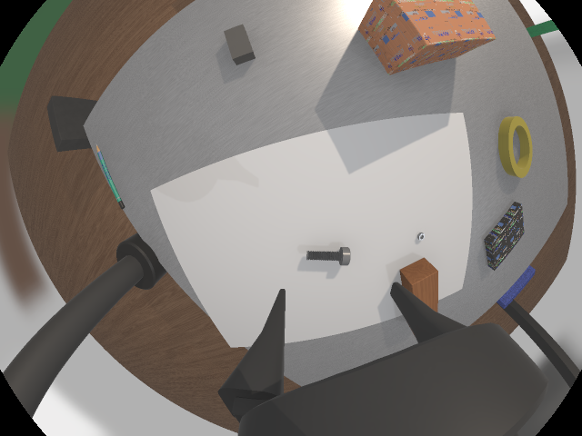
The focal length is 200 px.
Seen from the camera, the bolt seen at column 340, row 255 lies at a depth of 0.237 meters.
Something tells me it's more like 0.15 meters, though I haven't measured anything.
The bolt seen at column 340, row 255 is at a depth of 0.237 meters.
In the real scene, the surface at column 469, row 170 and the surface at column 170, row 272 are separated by 0.48 meters, point to point.
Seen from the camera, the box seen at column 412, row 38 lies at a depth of 0.108 meters.
